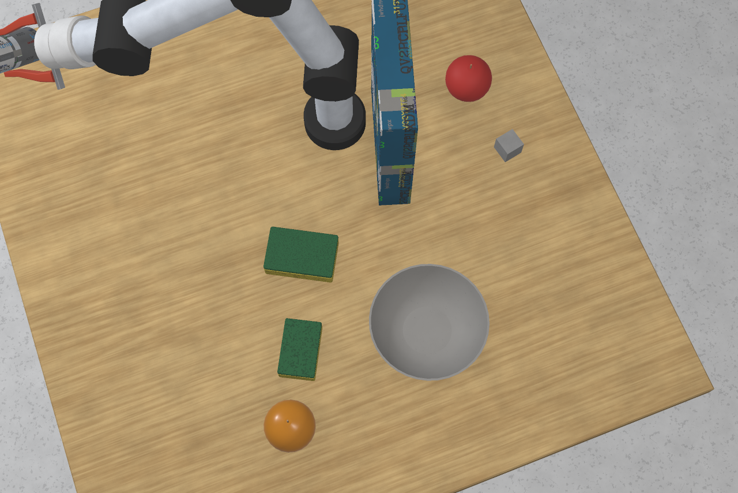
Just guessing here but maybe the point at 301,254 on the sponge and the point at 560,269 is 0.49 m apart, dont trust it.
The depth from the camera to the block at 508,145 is 1.65 m.
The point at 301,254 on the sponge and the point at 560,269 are 0.41 m apart.
